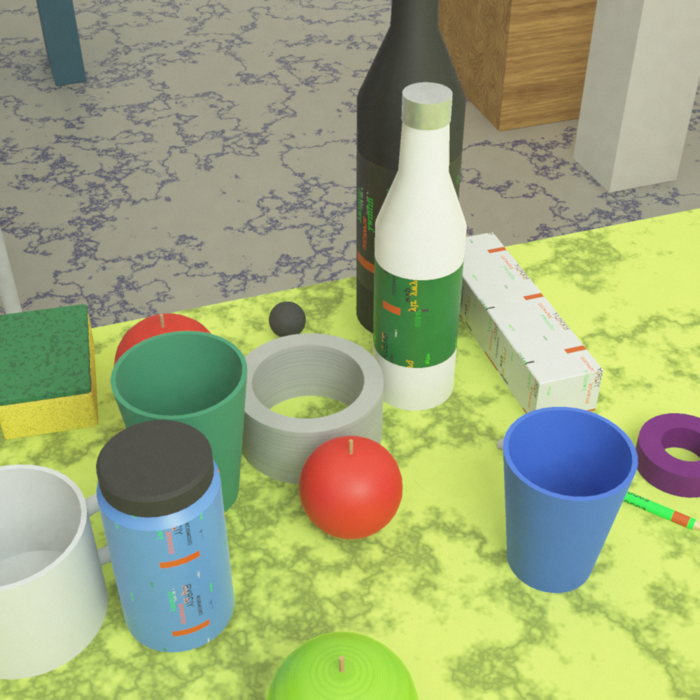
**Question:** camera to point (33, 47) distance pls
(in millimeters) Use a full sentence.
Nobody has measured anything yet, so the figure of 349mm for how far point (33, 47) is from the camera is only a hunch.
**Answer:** Seen from the camera, point (33, 47) lies at a depth of 3289mm.

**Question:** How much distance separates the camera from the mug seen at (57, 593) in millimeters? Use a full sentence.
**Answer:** The mug seen at (57, 593) sits 543mm from the camera.

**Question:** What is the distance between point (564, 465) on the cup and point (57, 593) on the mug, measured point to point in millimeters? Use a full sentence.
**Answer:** The Euclidean distance from point (564, 465) on the cup to point (57, 593) on the mug measures 302mm.

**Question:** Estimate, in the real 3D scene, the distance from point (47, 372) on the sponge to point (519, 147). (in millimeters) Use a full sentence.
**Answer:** The Euclidean distance from point (47, 372) on the sponge to point (519, 147) measures 2231mm.

